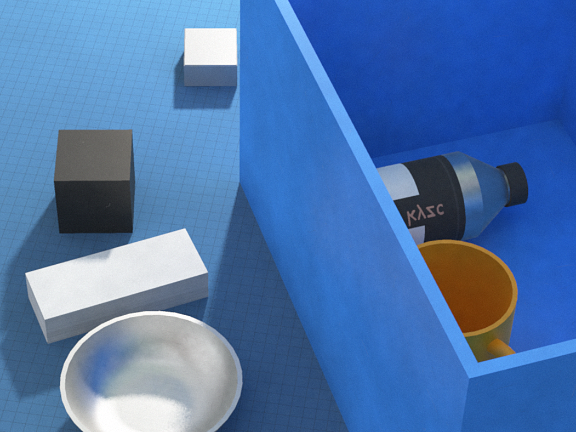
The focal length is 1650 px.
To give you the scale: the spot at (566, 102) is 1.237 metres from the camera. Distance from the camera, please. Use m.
1.237 metres
